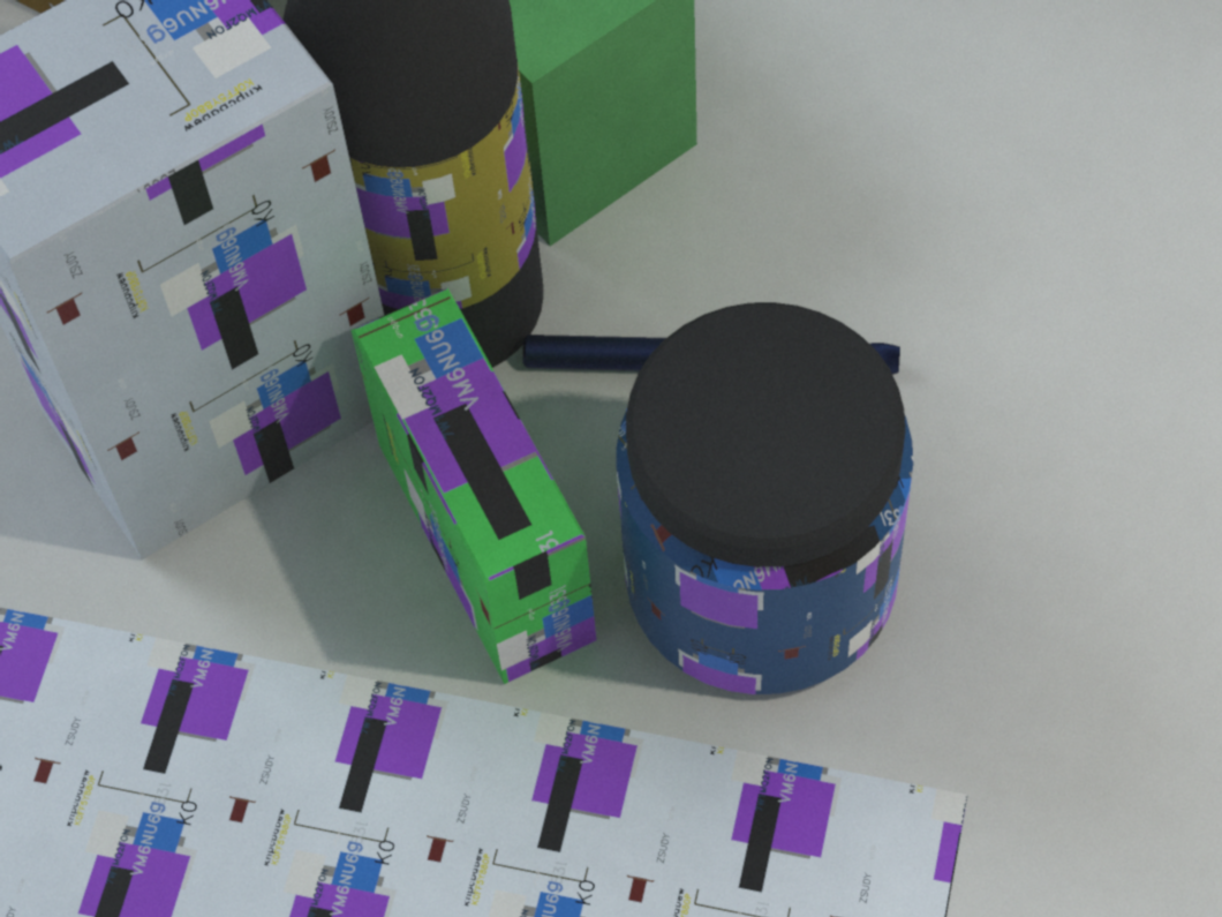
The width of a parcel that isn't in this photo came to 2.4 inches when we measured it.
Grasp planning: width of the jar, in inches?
3 inches, roughly.
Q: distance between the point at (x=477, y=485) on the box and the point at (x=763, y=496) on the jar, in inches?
Somewhere around 3.2 inches.
